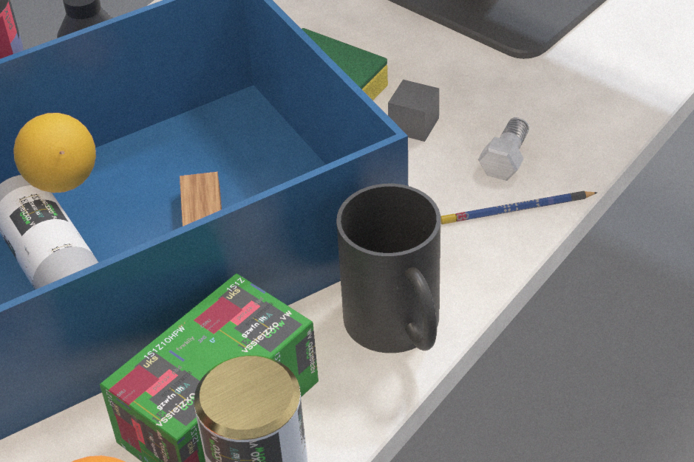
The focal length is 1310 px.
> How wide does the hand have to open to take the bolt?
31 millimeters
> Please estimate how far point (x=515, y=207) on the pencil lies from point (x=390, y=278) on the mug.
198 millimeters
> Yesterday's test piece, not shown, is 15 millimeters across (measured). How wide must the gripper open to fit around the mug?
72 millimeters
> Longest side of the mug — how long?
127 millimeters
